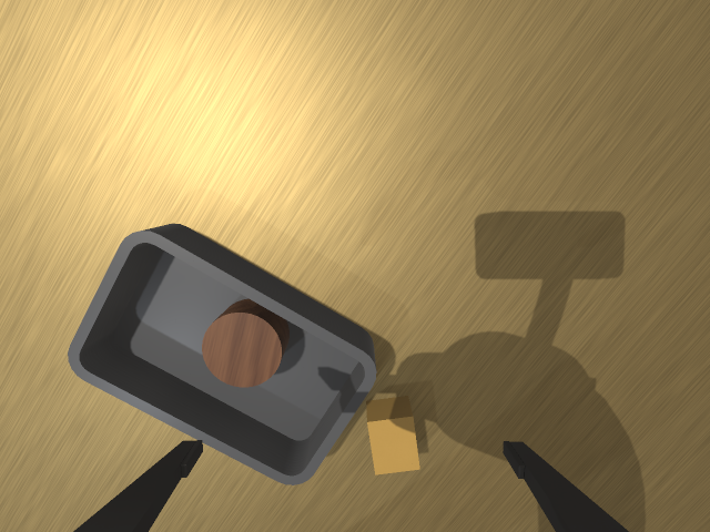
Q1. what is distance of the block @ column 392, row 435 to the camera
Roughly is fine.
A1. 0.25 meters

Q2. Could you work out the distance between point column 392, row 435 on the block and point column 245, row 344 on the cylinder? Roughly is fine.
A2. 0.1 meters

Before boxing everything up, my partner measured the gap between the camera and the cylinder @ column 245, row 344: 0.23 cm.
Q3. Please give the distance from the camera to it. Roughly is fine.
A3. That 0.23 cm doesn't fit this picture. I'd estimate 0.23 meters.

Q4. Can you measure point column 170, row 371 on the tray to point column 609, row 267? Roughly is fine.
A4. 0.28 meters

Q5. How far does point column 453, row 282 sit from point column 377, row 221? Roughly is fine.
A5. 0.06 meters

